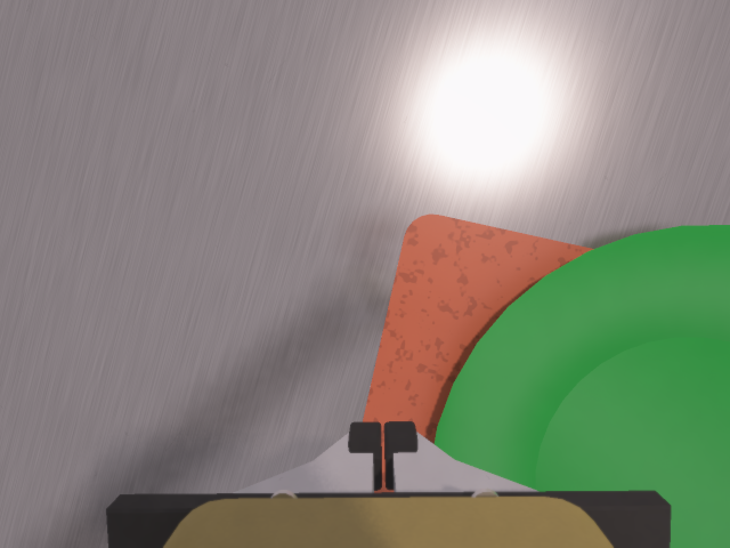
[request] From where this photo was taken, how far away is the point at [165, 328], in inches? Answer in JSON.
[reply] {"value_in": 10}
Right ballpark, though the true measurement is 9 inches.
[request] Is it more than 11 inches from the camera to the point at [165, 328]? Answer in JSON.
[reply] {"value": false}
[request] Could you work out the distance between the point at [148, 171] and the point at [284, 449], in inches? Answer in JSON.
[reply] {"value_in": 5}
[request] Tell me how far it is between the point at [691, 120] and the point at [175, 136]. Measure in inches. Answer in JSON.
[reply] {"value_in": 9}
